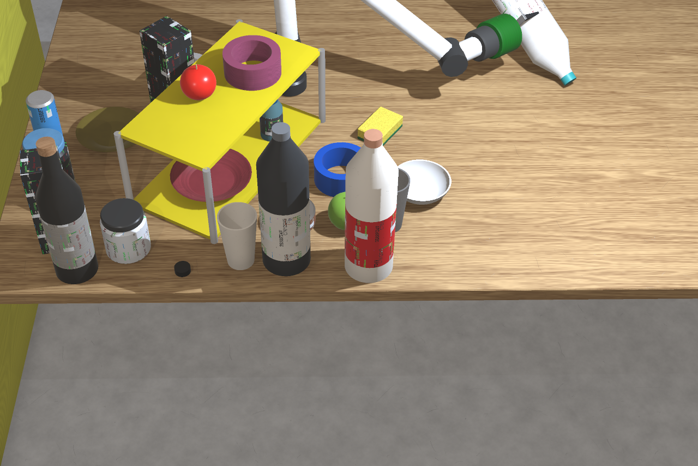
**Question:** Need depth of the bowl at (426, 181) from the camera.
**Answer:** Its depth is about 2.12 meters.

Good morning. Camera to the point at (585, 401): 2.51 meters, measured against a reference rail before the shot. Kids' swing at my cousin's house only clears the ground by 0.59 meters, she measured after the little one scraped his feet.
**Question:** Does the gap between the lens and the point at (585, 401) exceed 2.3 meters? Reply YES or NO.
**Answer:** YES

